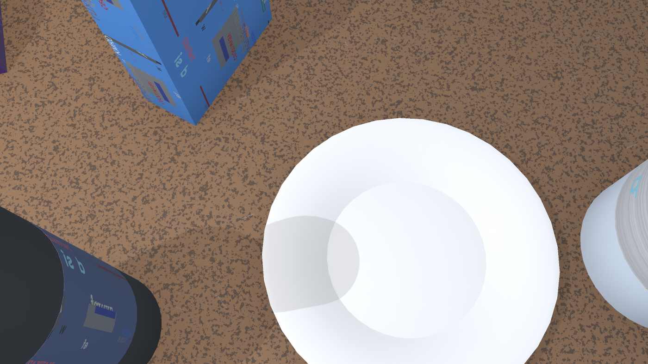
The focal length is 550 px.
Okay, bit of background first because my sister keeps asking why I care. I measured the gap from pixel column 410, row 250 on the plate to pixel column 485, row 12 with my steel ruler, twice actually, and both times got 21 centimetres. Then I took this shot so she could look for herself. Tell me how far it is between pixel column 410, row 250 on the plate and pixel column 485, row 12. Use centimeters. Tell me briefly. 21 centimetres, going by the figure you gave.
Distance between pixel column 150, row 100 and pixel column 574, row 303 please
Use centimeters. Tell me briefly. Straight line: 33.4 centimetres.
